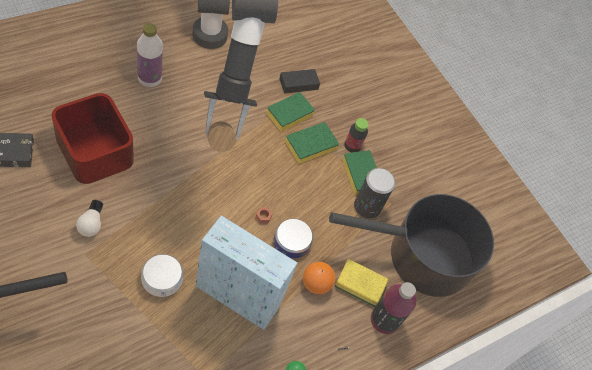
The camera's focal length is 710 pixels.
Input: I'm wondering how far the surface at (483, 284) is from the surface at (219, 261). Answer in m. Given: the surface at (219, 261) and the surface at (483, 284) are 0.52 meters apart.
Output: A string stretched from the surface at (219, 261) to the surface at (483, 284) would measure 0.52 meters.
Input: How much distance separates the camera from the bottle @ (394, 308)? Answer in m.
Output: The z-distance from the camera to the bottle @ (394, 308) is 1.16 meters.
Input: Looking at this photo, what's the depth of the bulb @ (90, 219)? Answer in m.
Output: Seen from the camera, the bulb @ (90, 219) lies at a depth of 1.21 meters.
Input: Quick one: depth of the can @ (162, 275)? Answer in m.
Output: The distance between the lens and the can @ (162, 275) is 1.19 meters.
